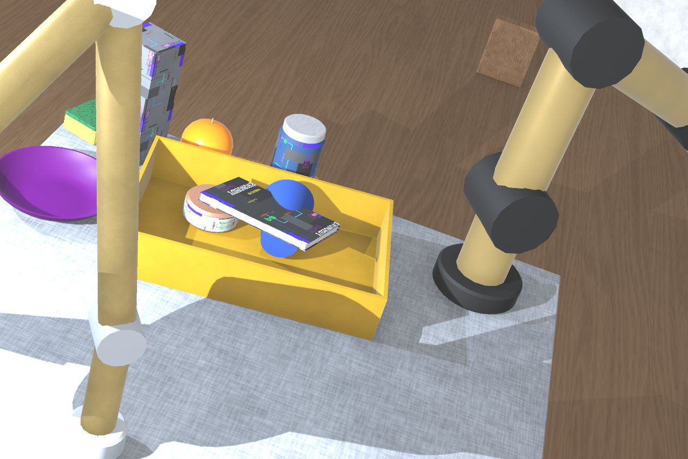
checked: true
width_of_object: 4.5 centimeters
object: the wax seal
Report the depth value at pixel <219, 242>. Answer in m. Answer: 1.62
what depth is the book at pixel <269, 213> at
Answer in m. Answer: 1.57
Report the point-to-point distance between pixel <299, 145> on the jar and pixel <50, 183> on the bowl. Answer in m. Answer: 0.38
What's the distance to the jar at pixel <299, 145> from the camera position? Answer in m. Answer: 1.71
